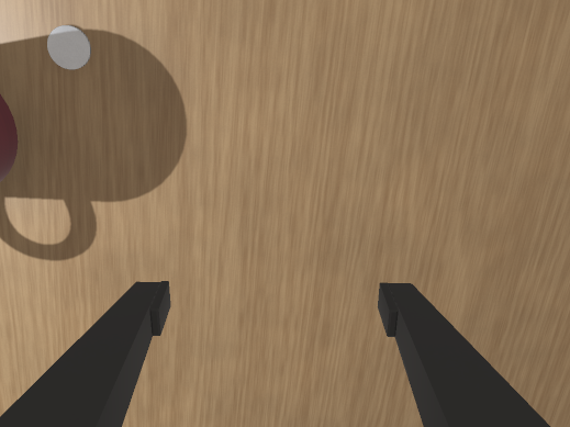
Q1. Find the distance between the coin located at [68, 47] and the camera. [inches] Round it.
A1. 11

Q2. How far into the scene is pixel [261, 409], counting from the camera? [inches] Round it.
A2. 15

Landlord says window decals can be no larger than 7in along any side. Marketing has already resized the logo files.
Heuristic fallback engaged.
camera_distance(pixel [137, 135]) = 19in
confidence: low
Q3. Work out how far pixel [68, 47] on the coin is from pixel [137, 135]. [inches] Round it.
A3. 2

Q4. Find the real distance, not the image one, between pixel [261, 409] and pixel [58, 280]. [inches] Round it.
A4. 6

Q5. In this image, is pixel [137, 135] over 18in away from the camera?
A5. No.

